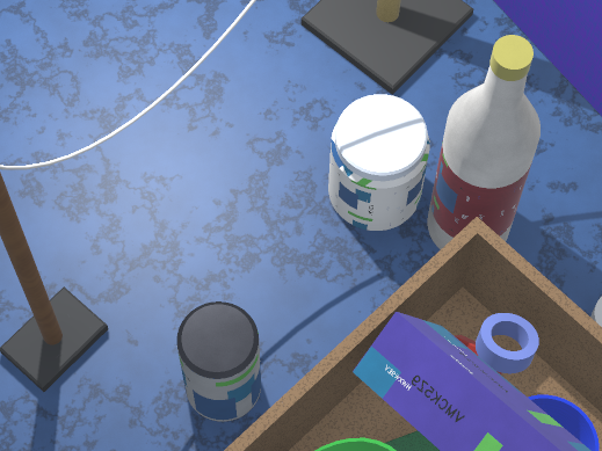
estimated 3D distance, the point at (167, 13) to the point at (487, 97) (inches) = 17
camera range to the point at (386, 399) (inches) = 46
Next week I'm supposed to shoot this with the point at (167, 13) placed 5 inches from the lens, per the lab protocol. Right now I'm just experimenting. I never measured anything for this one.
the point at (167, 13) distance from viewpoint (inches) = 58
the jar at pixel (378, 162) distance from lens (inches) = 50
